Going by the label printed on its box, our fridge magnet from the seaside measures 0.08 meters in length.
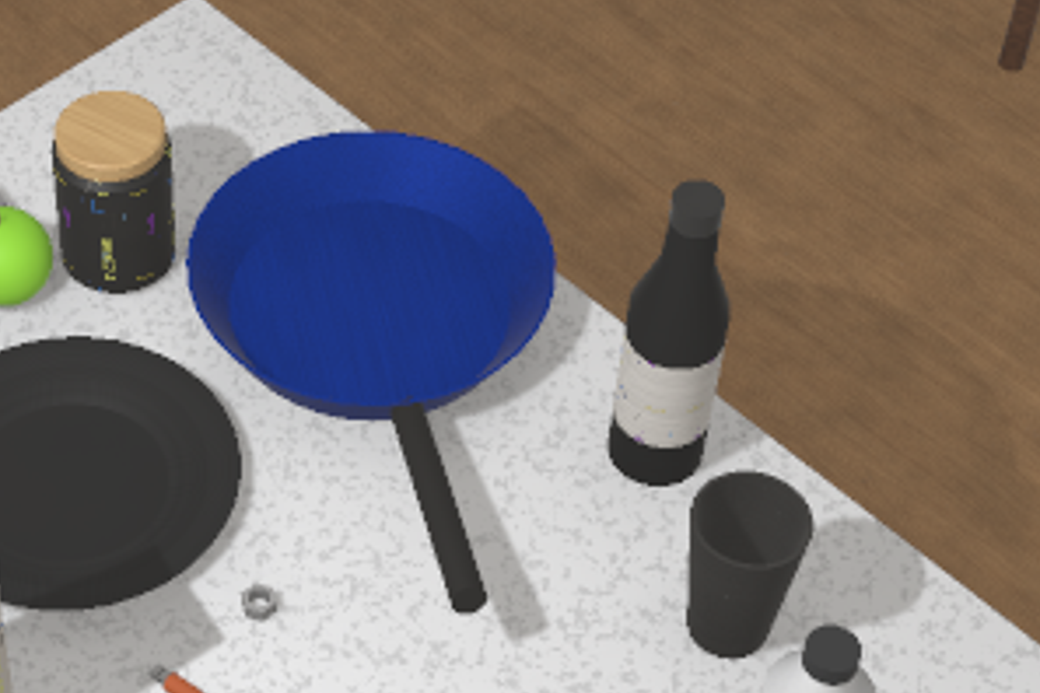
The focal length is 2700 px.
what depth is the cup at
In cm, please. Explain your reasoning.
Actual size ≈ 11.0 cm
Endpoints: (744, 657), (753, 475)
Size in pixels = √((753 − 744)² + (657 − 475)²) = 182 px
Depth = focal length × actual size ÷ size in pixels = 2700 × 11.0 ÷ 182 = 163.2 cm
